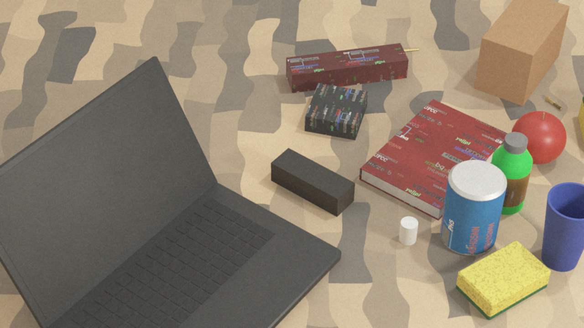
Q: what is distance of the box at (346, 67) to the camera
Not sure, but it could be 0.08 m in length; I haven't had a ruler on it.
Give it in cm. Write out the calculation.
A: True size ≈ 19.1 cm
Edges: (286, 75), (408, 60)
Size in pixels = √((408 − 286)² + (75 − 60)²) = 123 px
Focal length ≈ 1040 px
Depth = focal length × true size / size in pixels = 1040 × 19.1 / 123 = 161.5 cm
